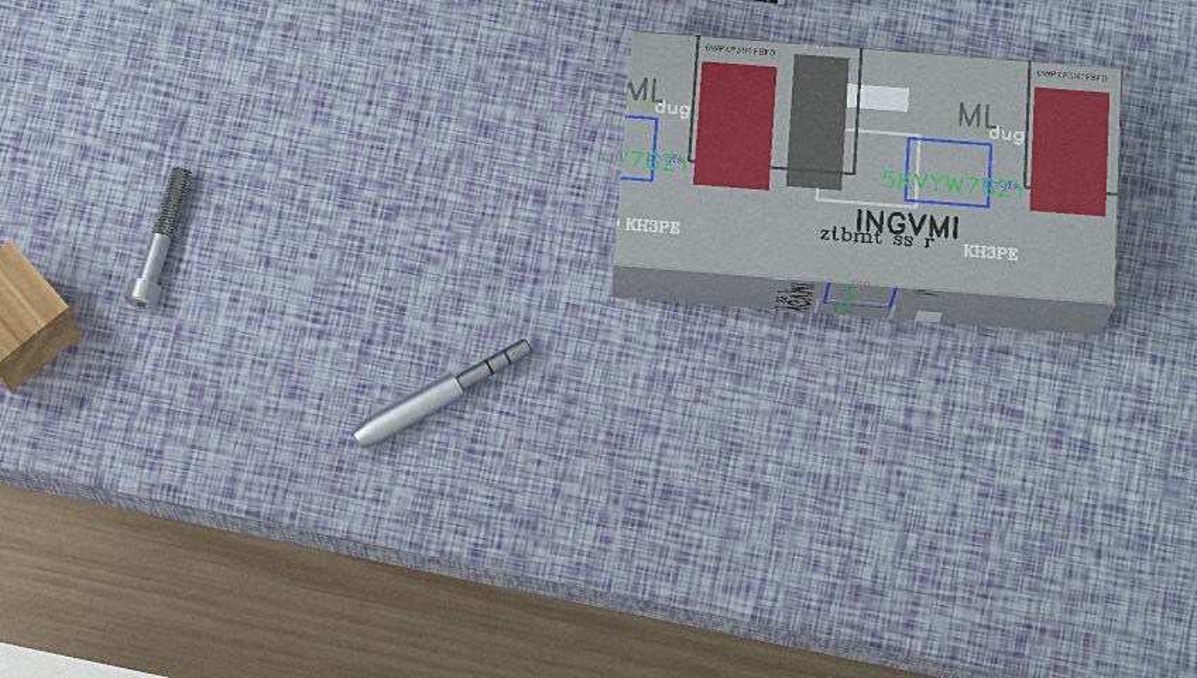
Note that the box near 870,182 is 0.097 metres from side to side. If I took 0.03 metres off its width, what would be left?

0.067 metres

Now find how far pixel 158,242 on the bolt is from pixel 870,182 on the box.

0.261 metres

